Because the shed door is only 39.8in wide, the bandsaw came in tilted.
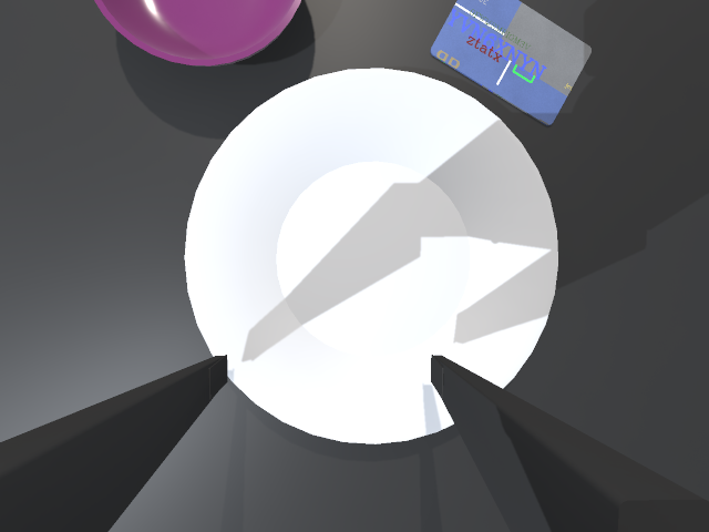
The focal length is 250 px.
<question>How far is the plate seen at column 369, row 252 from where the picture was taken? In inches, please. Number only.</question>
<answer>5.8</answer>
